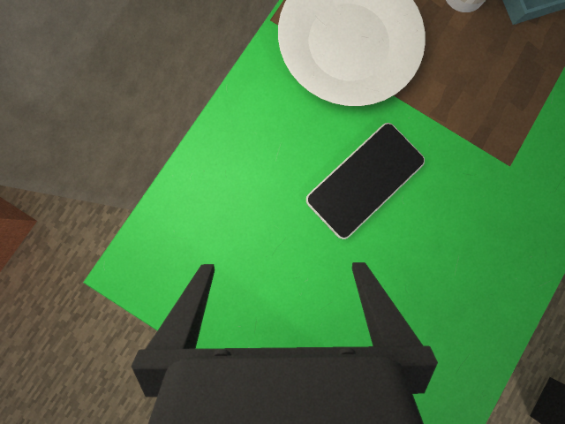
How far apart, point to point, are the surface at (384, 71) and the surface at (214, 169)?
roughly 26.4 cm
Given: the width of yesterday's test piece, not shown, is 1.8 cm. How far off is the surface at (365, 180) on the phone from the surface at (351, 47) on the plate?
roughly 18.6 cm
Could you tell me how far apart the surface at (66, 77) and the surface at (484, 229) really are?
roughly 72.3 cm
